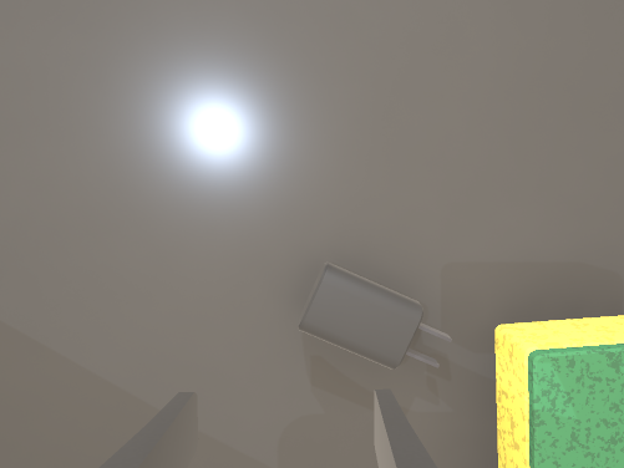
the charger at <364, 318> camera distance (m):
0.173
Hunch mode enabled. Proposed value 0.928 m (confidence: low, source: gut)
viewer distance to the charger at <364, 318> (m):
0.173
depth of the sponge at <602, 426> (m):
0.156
